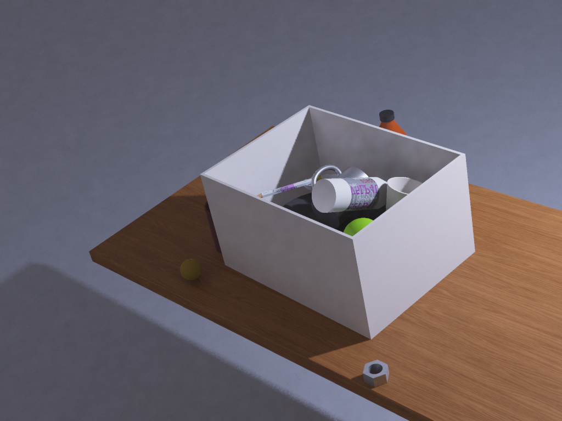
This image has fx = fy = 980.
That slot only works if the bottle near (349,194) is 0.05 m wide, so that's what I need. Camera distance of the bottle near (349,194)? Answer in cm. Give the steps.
Actual size ~ 5.8 cm
Endpoints: (349, 178), (350, 210)
Apparent size = sqrt((350 - 349)**2 + (210 - 178)**2) = 32 px
Distance = focal length * actual size / apparent size = 980 * 5.8 / 32 = 177.6 cm
